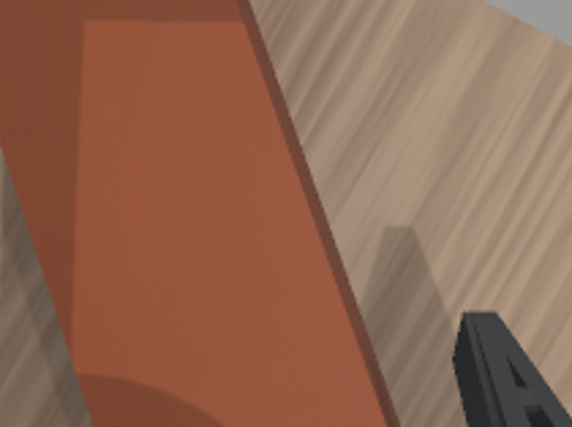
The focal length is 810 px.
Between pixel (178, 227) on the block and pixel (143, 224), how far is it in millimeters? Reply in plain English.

My estimate is 7 millimeters.

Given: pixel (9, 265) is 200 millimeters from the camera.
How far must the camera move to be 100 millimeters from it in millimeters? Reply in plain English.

That comes to 100 millimeters.

